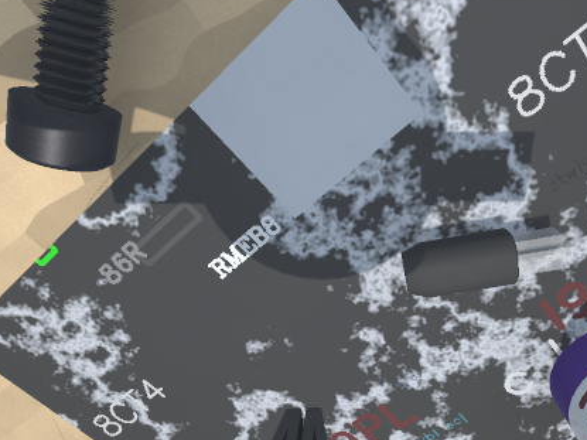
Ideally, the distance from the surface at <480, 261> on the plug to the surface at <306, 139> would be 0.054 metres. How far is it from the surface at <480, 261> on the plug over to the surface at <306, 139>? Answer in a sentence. The direct distance between the surface at <480, 261> on the plug and the surface at <306, 139> works out to 0.064 metres.
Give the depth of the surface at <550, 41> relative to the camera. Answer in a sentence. Measured from the camera, the surface at <550, 41> is 0.101 metres away.
